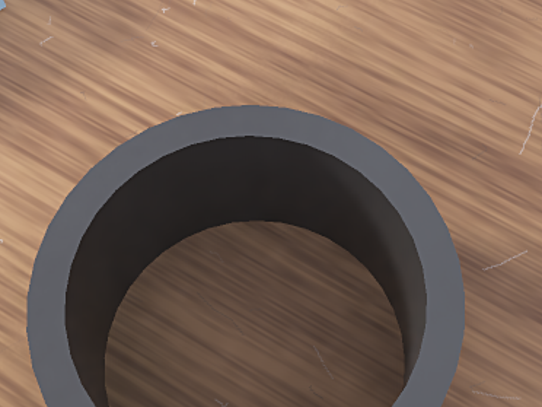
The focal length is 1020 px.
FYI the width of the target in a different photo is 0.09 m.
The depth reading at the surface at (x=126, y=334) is 0.26 m.
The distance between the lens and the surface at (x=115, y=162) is 0.23 m.
